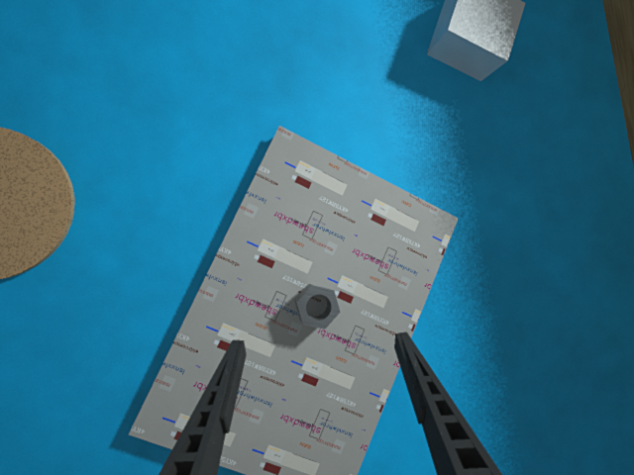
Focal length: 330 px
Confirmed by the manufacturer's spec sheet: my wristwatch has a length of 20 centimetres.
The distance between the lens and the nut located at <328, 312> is 21.9 centimetres.
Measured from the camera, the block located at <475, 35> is 23.9 centimetres away.
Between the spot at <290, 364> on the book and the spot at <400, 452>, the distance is 11 centimetres.
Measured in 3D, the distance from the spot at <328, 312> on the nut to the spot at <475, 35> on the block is 22.5 centimetres.
